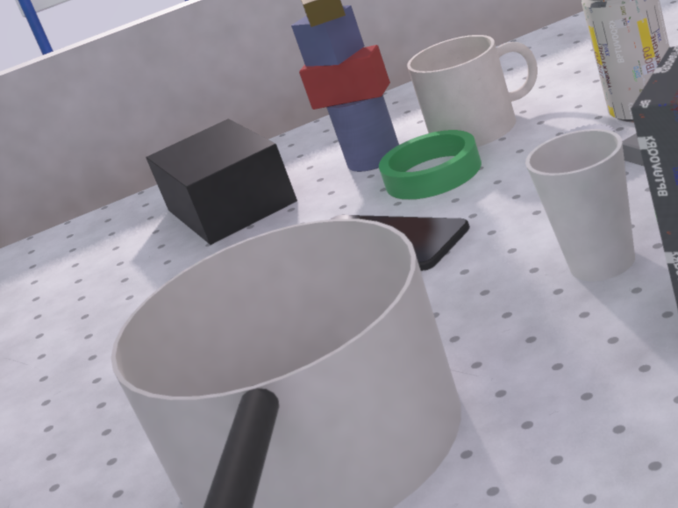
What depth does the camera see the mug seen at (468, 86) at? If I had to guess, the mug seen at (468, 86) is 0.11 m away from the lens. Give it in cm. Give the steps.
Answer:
Actual size ≈ 12.6 cm
Endpoints: (420, 106), (537, 70)
Size in pixels = sqrt((537 - 420)^2 + (106 - 70)^2) = 122 px
Focal length ≈ 1180 px
Distance = focal length * actual size / size in pixels = 1180 * 12.6 / 122 = 121.9 cm
